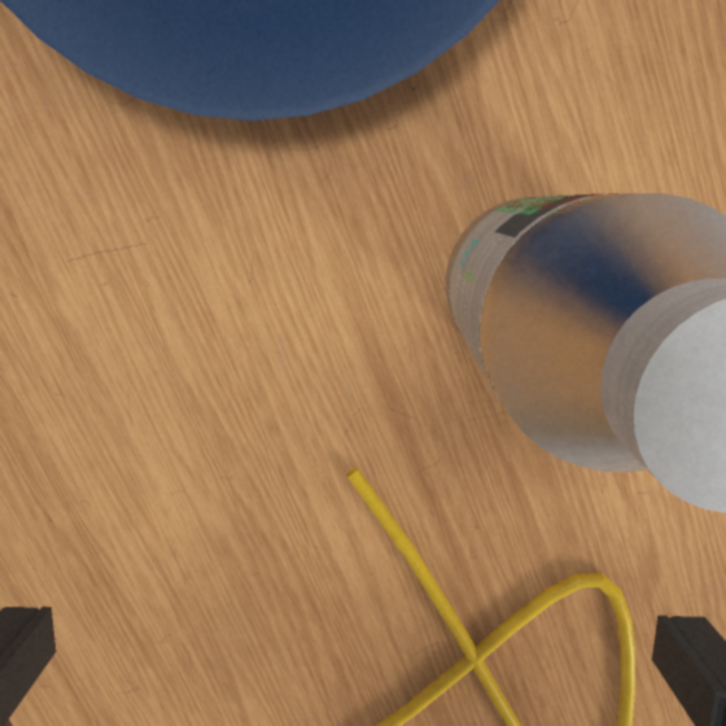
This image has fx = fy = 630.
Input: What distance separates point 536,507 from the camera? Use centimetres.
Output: Looks like 23 cm.
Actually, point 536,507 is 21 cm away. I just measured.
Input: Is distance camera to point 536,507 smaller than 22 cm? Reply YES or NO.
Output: YES
